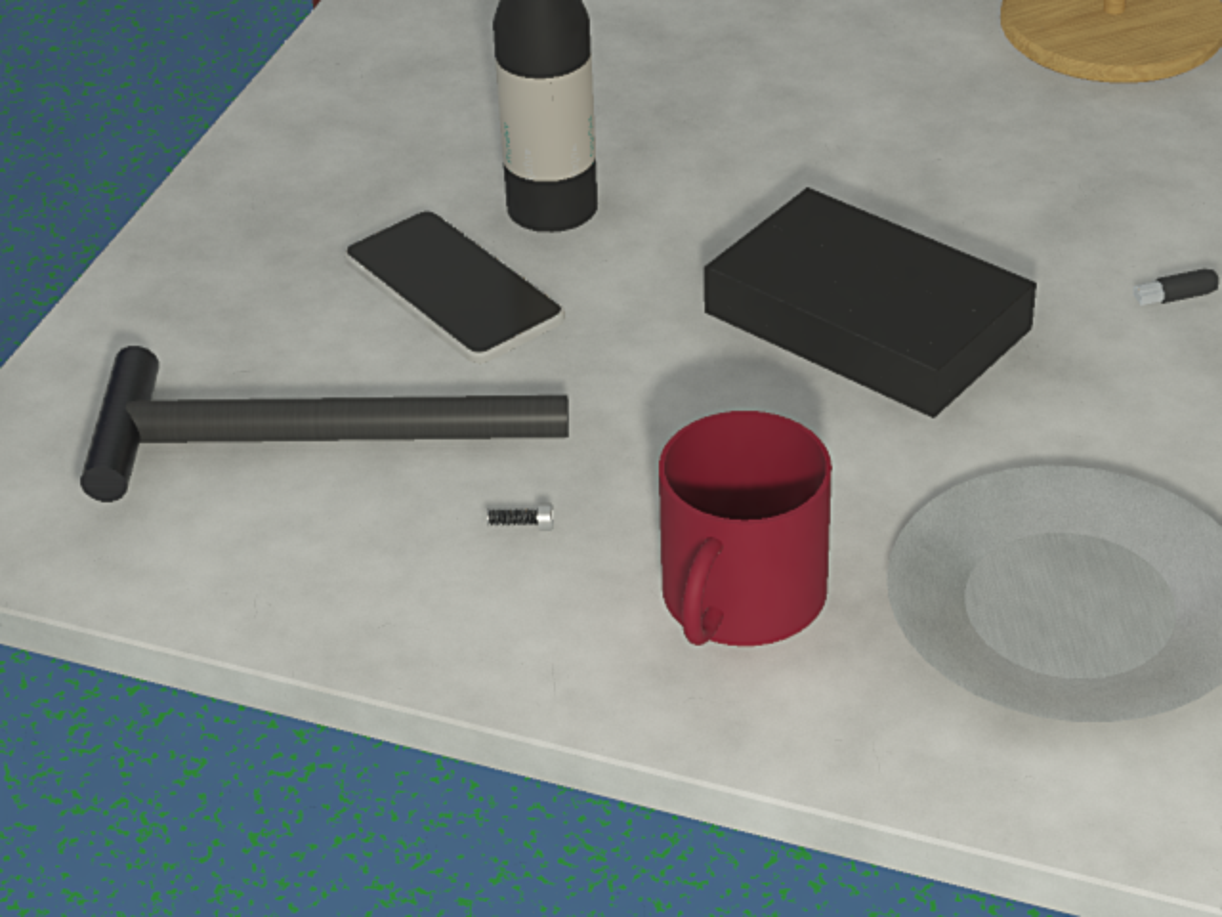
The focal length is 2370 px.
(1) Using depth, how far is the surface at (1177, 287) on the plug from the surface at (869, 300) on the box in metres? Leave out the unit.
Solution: 0.2
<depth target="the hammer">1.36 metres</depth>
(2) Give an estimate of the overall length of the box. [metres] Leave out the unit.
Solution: 0.17
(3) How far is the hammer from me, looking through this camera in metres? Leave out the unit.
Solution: 1.36
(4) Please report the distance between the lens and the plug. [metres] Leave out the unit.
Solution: 1.44
